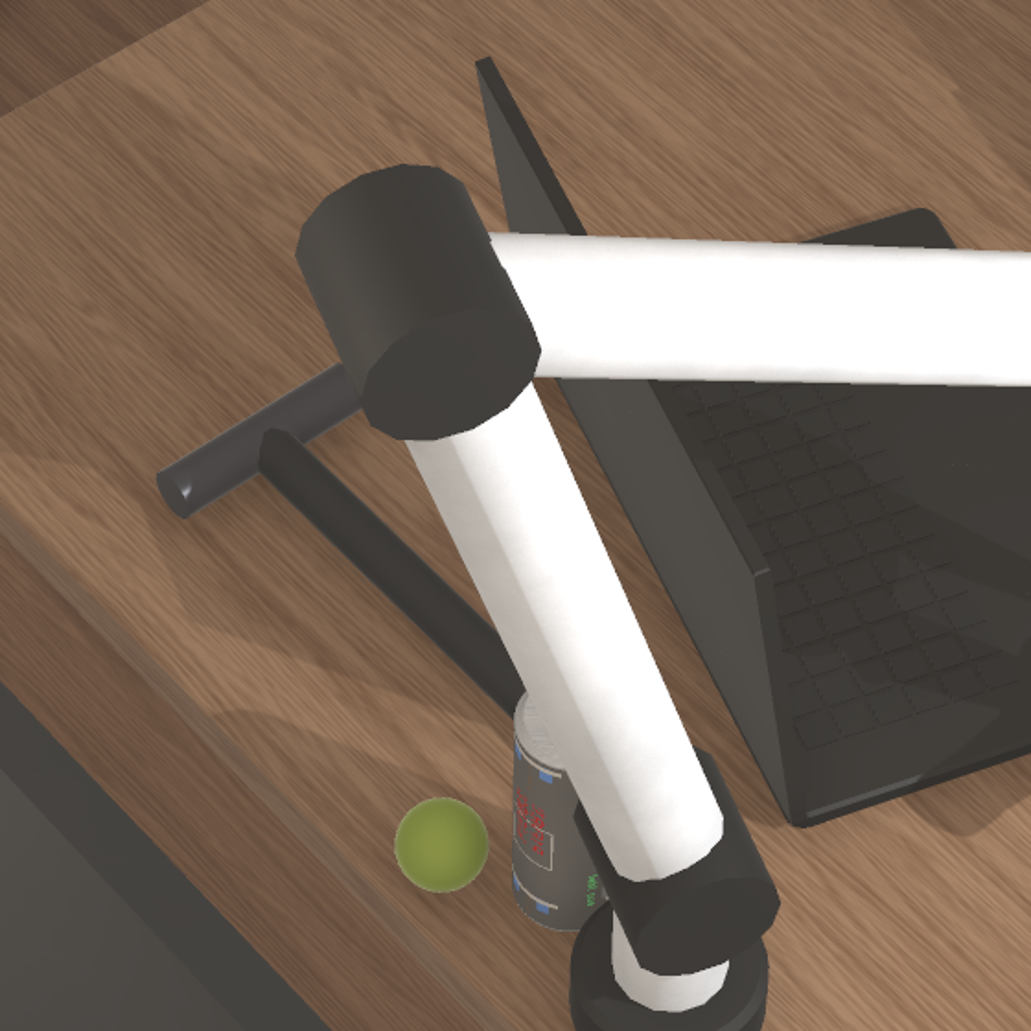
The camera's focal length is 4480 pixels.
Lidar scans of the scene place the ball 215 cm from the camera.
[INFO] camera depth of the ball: 215 cm.
